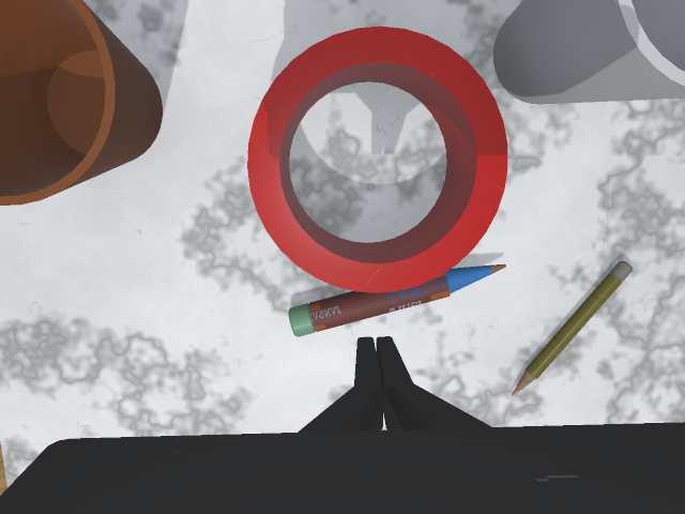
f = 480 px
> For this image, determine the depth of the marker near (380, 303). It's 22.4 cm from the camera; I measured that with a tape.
22.4 cm.
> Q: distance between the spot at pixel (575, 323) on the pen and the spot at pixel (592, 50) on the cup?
14.6 cm.
